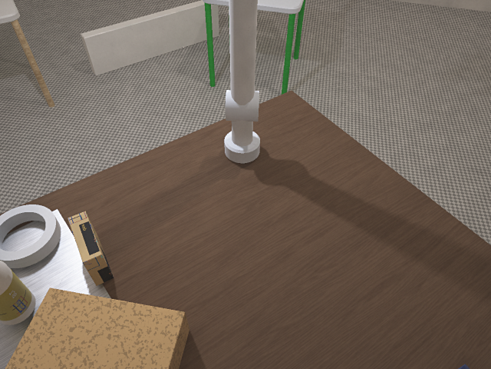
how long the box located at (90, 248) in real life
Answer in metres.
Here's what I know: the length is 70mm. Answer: 0.07 m
